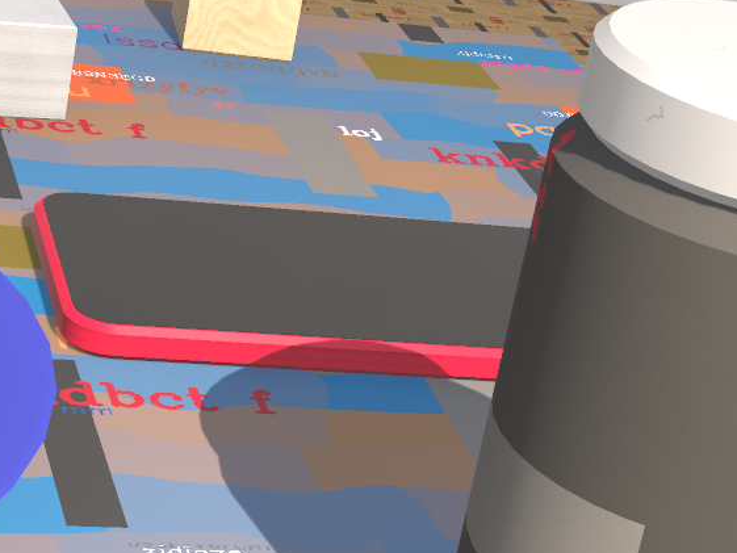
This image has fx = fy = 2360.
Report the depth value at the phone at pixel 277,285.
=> Roughly 53.7cm.
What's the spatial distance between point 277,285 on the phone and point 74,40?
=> It comes to 12.3cm.
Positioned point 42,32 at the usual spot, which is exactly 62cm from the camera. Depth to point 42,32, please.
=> 62cm.
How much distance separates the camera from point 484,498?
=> It's 37.6cm away.
